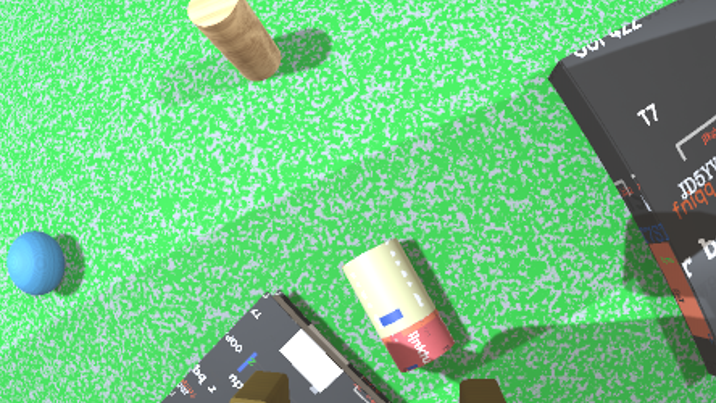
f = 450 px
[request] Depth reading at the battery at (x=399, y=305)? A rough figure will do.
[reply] Around 17 cm.
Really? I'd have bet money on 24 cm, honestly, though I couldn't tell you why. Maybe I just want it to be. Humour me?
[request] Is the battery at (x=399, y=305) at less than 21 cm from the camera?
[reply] Yes.
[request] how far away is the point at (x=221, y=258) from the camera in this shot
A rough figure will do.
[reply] Around 21 cm.
